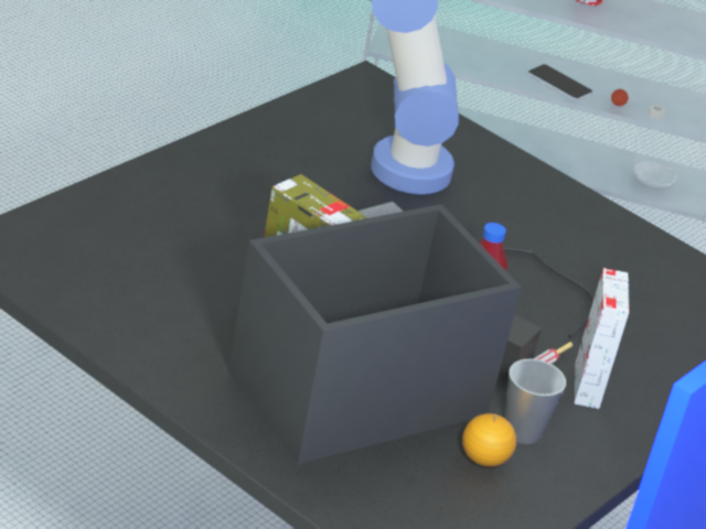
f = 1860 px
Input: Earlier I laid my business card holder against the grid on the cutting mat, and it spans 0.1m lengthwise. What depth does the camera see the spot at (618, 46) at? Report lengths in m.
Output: 4.96m
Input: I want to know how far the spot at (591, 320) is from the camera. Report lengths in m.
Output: 2.61m
